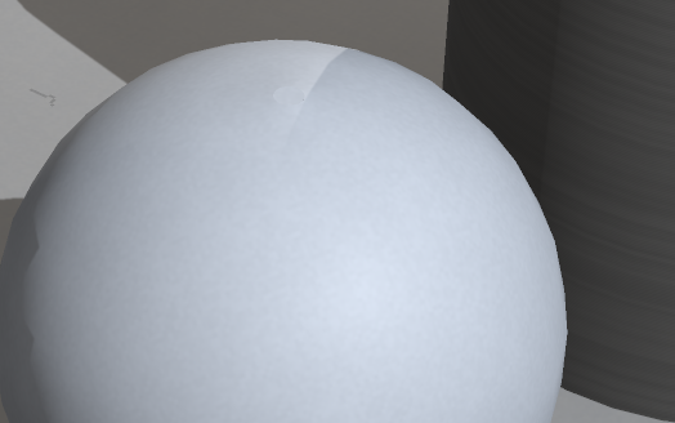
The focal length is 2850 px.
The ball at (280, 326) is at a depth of 0.301 m.
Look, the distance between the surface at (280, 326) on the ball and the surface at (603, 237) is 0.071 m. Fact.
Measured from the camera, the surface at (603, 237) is 0.361 m away.
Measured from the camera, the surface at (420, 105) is 0.321 m away.
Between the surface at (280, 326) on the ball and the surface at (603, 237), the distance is 0.071 m.
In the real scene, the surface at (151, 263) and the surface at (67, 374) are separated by 0.016 m, point to point.
